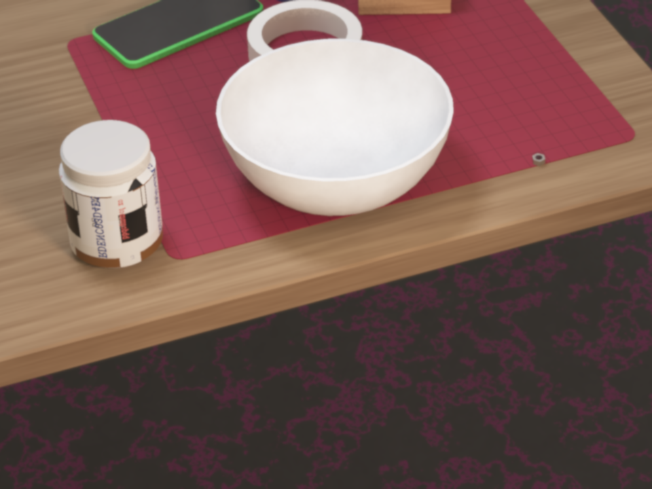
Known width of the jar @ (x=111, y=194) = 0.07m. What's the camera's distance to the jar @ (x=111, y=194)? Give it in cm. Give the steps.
Real span: about 7.0 cm (given)
Opposite edges: (64, 200), (157, 188)
Apparent span = sqrt((157 - 64)^2 + (200 - 188)^2) = 94 px
Focal length: about 1820 px
Distance from the camera = focal length * real span / apparent span = 1820 * 7.0 / 94 = 135.5 cm
